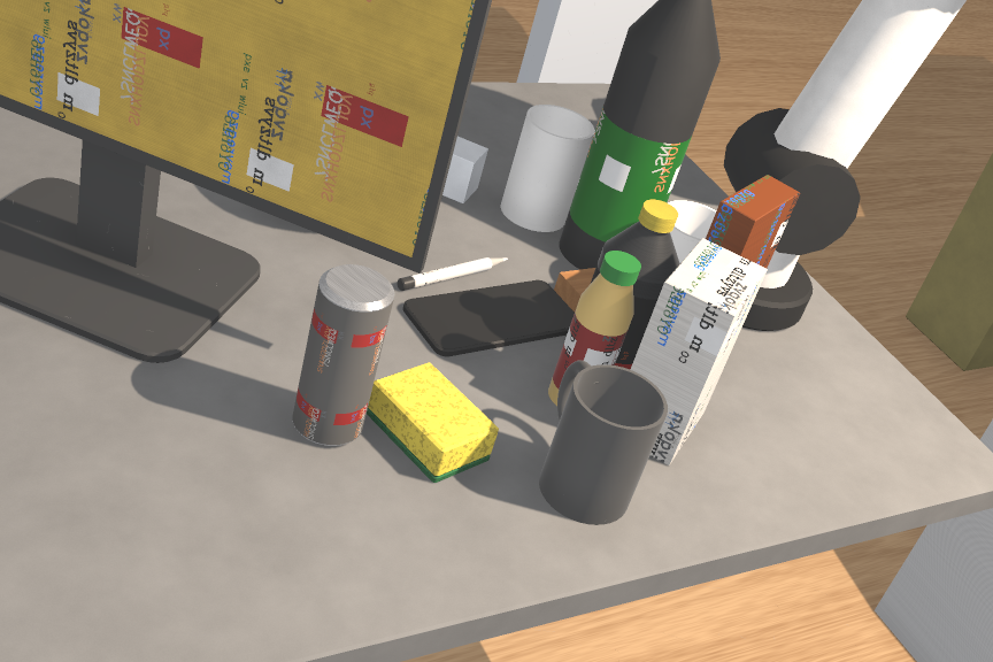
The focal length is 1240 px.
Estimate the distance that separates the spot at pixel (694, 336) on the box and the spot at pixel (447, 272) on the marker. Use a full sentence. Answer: Going straight from the spot at pixel (694, 336) on the box to the spot at pixel (447, 272) on the marker covers 0.281 m.
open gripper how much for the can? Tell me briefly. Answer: In reality, the can is 0.052 m wide.
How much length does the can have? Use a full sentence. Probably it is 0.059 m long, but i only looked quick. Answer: The true length of the can, not its pixel size, is 0.139 m.
